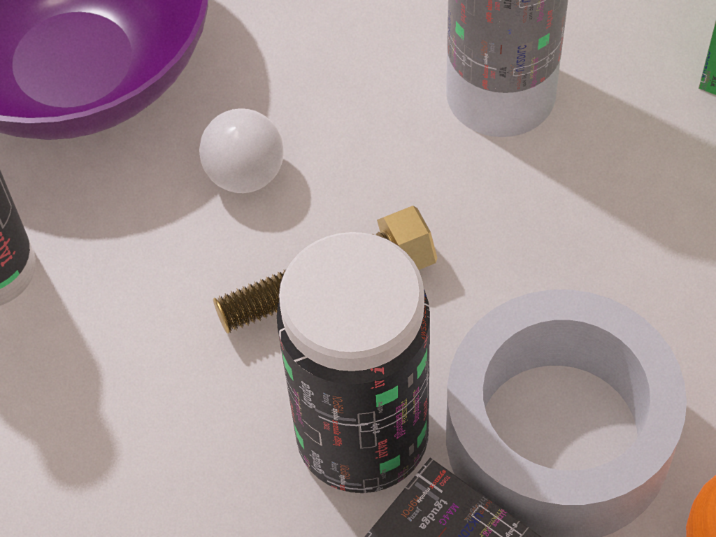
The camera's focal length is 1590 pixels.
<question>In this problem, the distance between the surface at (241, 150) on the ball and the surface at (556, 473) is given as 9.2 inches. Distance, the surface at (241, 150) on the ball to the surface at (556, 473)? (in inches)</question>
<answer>9.2 inches.</answer>
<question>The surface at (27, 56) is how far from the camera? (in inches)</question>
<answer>Around 34.8 inches.</answer>
